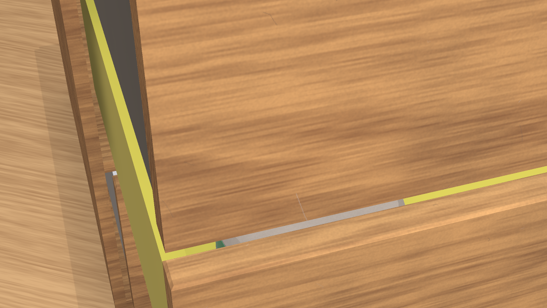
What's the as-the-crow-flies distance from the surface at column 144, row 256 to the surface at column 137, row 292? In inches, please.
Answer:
5.9 inches
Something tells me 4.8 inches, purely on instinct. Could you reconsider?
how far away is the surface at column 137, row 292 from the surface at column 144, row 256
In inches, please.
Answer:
5.9 inches
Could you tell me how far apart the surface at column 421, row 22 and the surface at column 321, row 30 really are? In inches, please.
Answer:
1.1 inches
